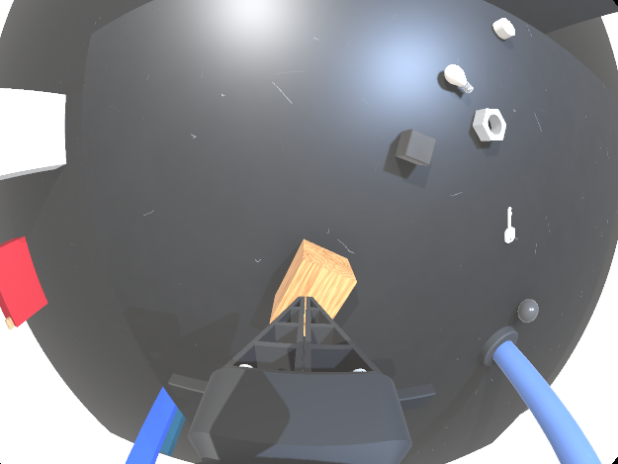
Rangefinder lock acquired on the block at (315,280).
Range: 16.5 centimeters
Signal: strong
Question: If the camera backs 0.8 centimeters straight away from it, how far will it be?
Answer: 17.3 centimeters

